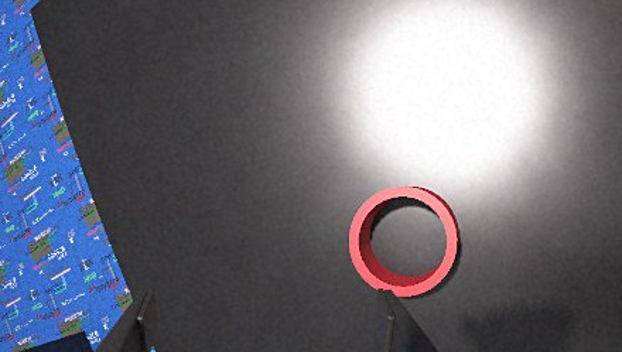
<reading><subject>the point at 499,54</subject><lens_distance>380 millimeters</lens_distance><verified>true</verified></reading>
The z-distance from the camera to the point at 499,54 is 380 millimeters.
